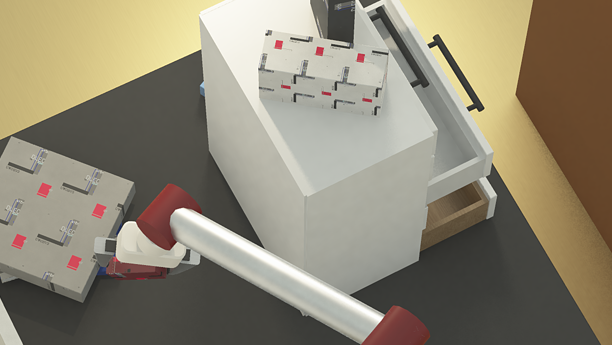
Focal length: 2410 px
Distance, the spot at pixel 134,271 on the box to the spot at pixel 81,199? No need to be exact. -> 0.2m
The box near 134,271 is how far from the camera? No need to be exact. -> 3.5m
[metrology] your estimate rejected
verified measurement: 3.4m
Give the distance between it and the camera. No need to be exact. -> 3.4m
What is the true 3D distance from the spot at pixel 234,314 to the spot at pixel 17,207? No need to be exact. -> 0.4m
